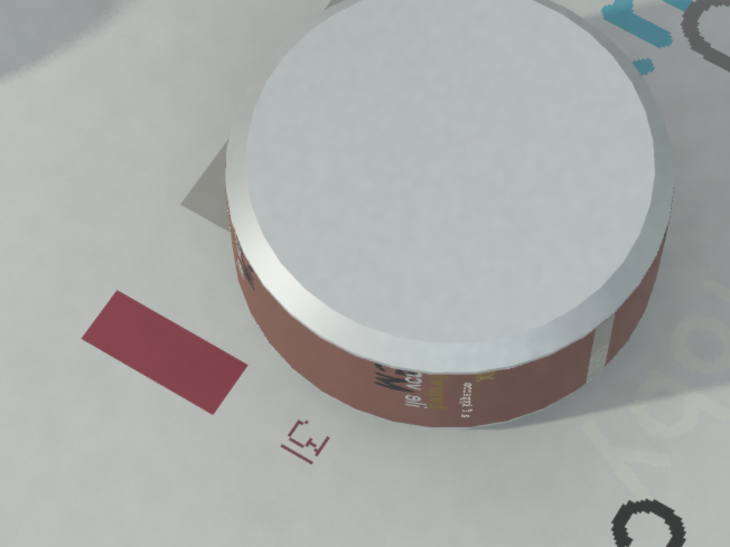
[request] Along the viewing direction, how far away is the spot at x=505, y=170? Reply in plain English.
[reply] The camera is 0.466 metres from the spot at x=505, y=170.
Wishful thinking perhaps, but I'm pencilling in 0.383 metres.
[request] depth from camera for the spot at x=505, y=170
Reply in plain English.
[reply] The spot at x=505, y=170 sits about 0.466 metres away.
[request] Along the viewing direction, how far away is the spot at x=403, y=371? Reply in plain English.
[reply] Approximately 0.454 metres.
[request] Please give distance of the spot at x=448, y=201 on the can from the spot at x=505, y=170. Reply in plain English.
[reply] I'd say 0.013 metres.
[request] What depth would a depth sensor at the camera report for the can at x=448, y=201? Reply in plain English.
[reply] Roughly 0.463 metres.
